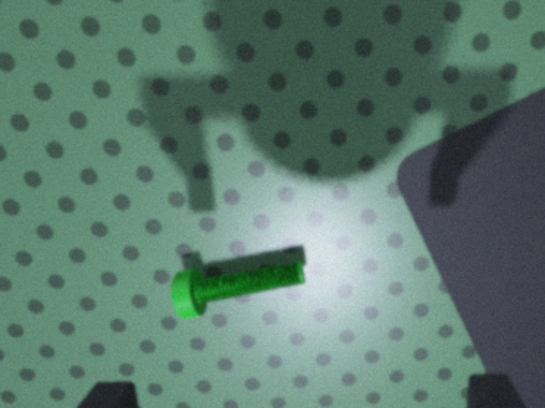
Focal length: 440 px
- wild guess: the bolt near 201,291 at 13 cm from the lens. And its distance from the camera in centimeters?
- 18 cm
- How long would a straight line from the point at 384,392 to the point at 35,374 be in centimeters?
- 15.5 cm
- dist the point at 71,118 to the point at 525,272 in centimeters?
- 19.1 cm
